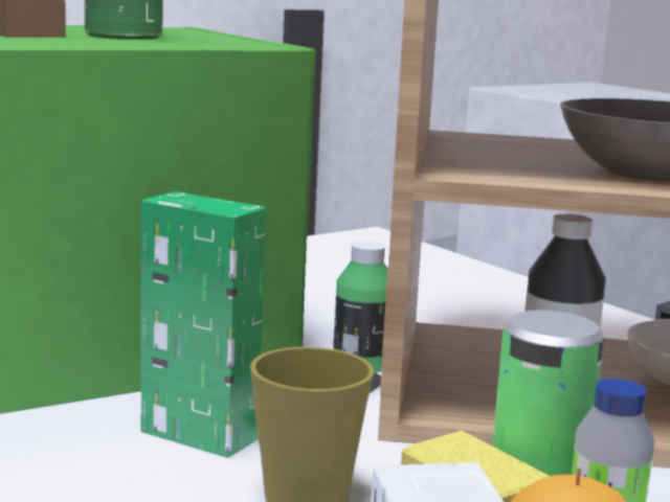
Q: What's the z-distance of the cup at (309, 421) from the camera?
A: 69.2 cm
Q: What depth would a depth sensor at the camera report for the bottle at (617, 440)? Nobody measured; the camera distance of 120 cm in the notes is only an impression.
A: 66.9 cm
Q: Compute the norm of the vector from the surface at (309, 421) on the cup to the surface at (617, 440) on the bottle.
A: 18.7 cm
